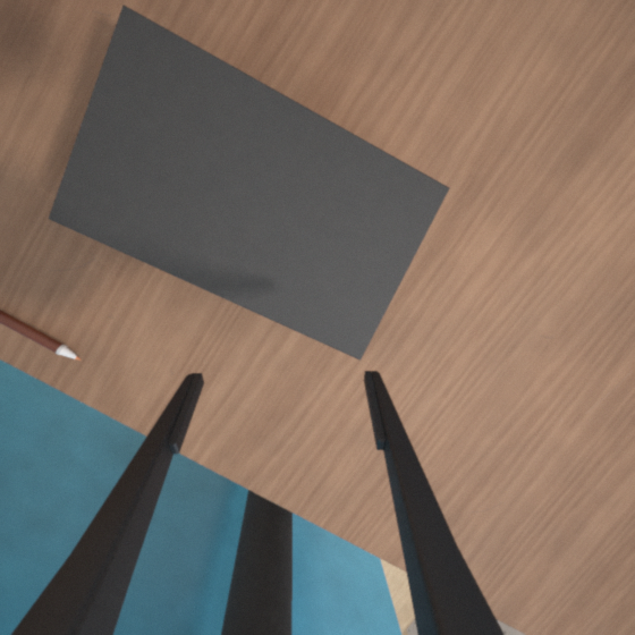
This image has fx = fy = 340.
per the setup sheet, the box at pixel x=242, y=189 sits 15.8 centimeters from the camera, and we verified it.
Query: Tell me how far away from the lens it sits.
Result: That's 15.8 centimeters.
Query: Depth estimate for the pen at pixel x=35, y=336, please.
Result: 21.4 centimeters from the camera.
